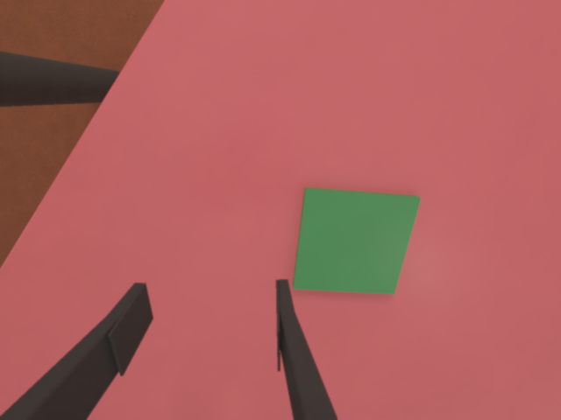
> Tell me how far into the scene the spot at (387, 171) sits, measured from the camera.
21.1 centimeters.
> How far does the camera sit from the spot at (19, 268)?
22.7 centimeters.
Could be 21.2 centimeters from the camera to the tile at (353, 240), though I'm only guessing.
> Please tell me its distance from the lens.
22.3 centimeters.
